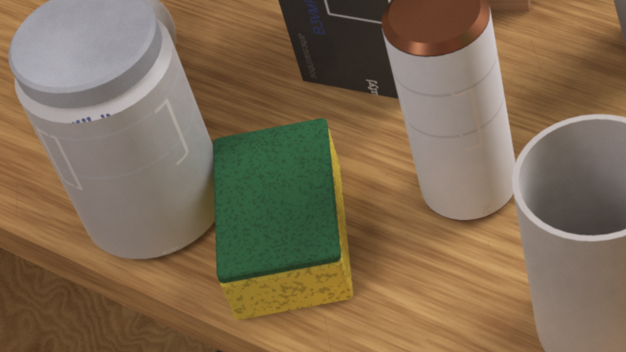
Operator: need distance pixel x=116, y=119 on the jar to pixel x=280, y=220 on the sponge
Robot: 0.099 meters.
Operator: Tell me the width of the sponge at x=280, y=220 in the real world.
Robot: 0.067 meters.
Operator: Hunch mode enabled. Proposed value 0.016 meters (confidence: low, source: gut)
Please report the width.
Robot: 0.067 meters.
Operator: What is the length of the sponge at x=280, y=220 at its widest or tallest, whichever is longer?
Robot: 0.103 meters.
